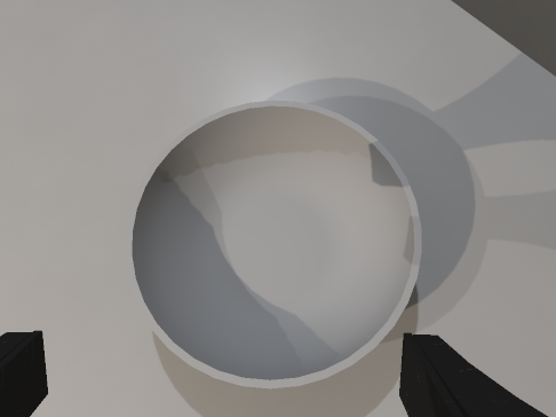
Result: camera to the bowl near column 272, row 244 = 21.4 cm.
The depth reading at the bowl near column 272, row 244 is 21.4 cm.
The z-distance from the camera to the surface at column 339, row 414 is 19.3 cm.
